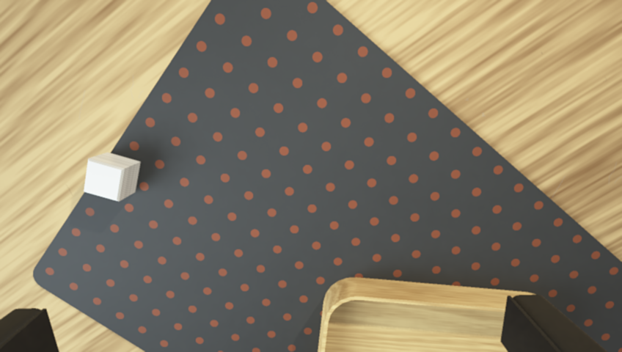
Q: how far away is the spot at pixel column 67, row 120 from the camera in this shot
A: approx. 20 centimeters
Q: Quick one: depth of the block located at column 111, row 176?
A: approx. 19 centimeters
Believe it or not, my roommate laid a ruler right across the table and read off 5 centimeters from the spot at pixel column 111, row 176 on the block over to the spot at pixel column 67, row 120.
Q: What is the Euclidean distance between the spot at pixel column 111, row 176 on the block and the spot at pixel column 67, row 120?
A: 5 centimeters
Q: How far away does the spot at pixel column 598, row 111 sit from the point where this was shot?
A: approx. 20 centimeters
